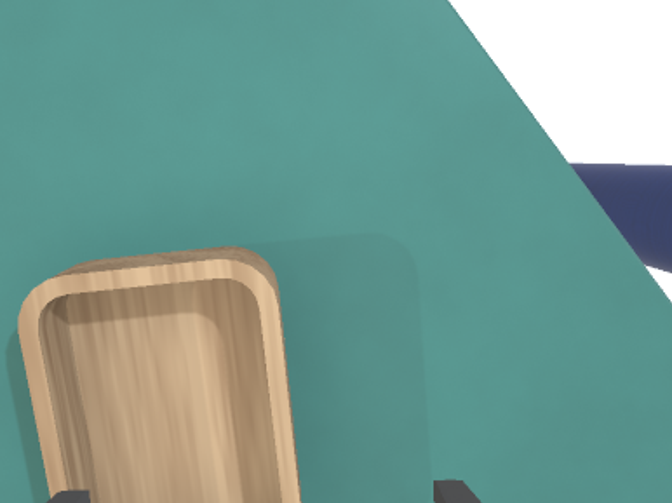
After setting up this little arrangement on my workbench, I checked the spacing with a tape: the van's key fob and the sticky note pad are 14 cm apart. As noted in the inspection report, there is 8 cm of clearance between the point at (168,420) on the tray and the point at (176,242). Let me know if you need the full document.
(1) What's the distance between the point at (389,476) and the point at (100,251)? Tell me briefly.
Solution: 16.6 cm
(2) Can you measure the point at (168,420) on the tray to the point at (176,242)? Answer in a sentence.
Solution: It's 8 cm.
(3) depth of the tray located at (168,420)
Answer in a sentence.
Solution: The depth is 25.7 cm.
